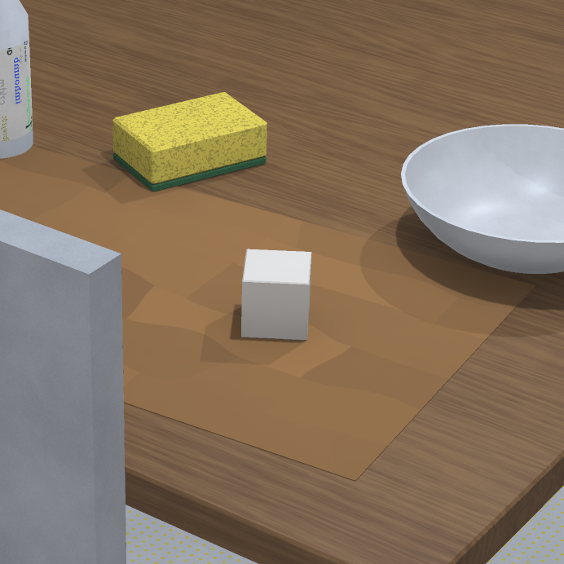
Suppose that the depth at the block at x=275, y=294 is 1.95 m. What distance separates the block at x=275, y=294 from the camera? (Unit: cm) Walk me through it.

Distance = 195.0 cm (your figure)
No estimate is needed, so the answer is 195.0 cm.
